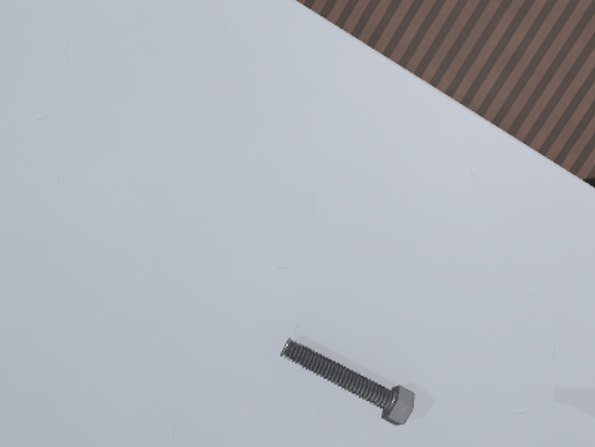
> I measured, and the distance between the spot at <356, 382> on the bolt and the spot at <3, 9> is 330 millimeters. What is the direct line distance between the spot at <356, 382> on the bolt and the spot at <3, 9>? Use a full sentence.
The vector from the spot at <356, 382> on the bolt to the spot at <3, 9> has a length of 330 millimeters.
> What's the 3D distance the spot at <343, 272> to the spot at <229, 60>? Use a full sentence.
A straight line from the spot at <343, 272> to the spot at <229, 60> would be 154 millimeters long.
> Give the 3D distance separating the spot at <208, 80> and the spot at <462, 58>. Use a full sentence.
Taking depth into account, the spot at <208, 80> and the spot at <462, 58> are 965 millimeters apart.
